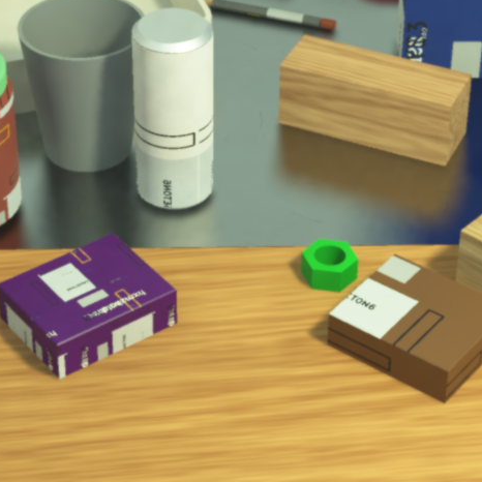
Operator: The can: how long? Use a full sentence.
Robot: The overall length of the can works out to 0.139 m.
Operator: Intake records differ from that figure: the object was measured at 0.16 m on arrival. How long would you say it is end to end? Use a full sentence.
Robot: The longest visible dimension of the can is 0.16 m.
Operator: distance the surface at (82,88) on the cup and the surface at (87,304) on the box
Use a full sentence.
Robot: The Euclidean distance from the surface at (82,88) on the cup to the surface at (87,304) on the box measures 0.2 m.
